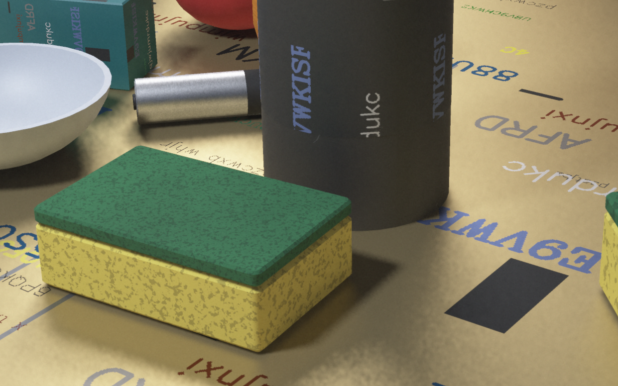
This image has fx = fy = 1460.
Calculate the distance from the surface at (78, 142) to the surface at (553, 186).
Somewhere around 21 cm.
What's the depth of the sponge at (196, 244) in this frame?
Looks like 49.5 cm.
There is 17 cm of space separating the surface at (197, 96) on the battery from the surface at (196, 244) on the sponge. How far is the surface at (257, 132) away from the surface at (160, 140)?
It comes to 4.3 cm.
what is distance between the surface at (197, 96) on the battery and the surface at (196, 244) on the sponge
It's 17 cm, as stated.
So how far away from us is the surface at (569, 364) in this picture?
47.2 cm from the camera.
